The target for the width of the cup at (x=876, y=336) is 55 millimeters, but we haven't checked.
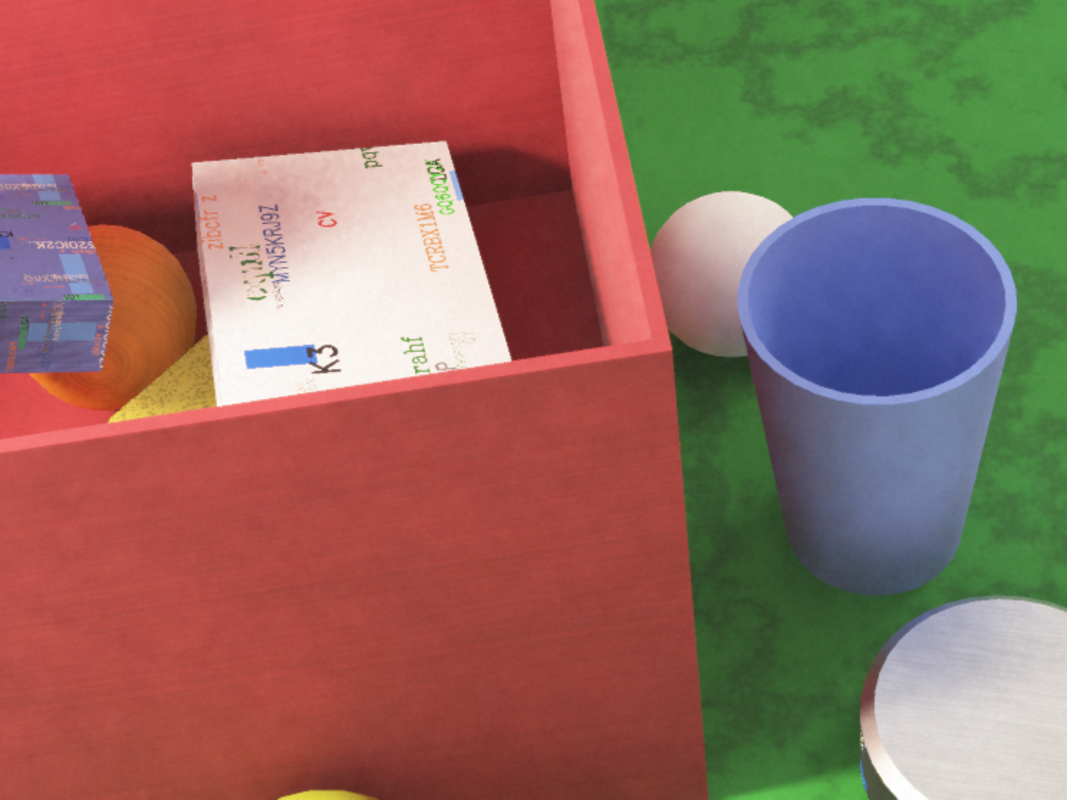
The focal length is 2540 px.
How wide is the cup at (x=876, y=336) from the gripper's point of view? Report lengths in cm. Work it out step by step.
Distance ≈ 74.0 cm
Endpoints: (750, 364), (988, 423)
Size in the image = √((988 − 750)² + (423 − 364)²) = 245 px
Real size = distance × size in the image ÷ focal length = 74.0 × 245 ÷ 2540 = 7.1 cm
